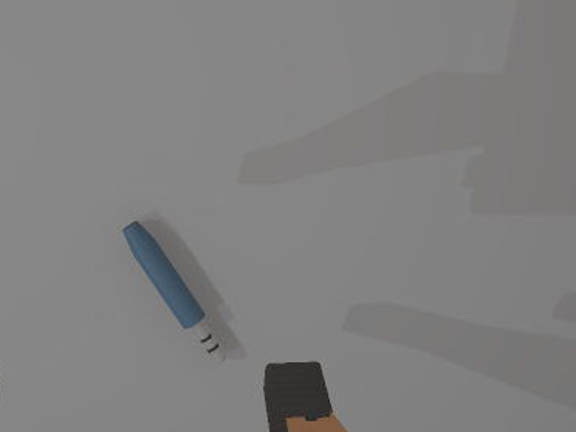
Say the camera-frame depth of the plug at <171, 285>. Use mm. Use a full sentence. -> The camera sees the plug at <171, 285> at a depth of 175 millimeters.
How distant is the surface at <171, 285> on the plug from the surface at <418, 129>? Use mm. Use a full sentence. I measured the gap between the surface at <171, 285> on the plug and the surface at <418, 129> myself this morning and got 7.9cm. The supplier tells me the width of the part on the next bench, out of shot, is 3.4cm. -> The 3D distance between the surface at <171, 285> on the plug and the surface at <418, 129> comes to 79 millimeters.
